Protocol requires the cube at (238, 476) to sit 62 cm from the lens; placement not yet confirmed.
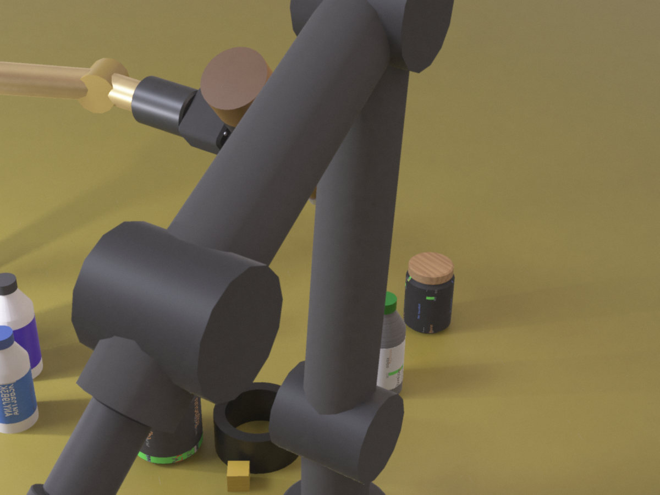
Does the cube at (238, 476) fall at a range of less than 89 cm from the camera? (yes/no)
No.
